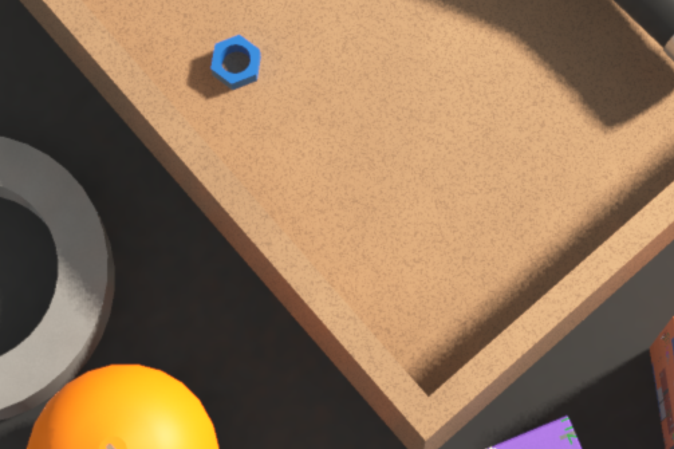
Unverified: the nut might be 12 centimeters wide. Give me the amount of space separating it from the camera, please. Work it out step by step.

Real size ≈ 2.0 cm
Edge pixels: (213, 59), (259, 65)
Size in the image = sqrt((259 - 213)^2 + (65 - 59)^2) = 46 px
Focal length ≈ 2070 px
Distance from the camera = focal length * real size / size in the image = 2070 * 2.0 / 46 = 90.0 cm
